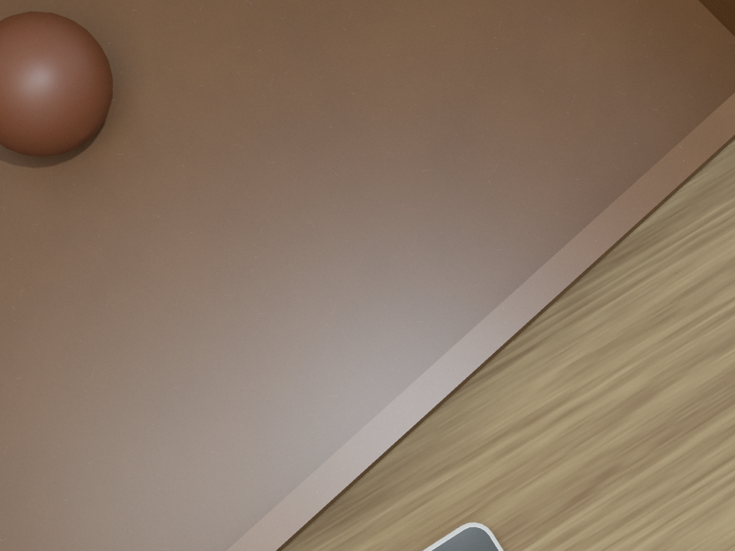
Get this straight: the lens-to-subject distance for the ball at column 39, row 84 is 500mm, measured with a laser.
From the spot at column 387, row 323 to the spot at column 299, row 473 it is 71mm.
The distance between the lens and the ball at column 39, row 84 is 500mm.
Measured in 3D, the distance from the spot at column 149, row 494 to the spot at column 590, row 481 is 178mm.
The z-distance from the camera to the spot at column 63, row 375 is 534mm.
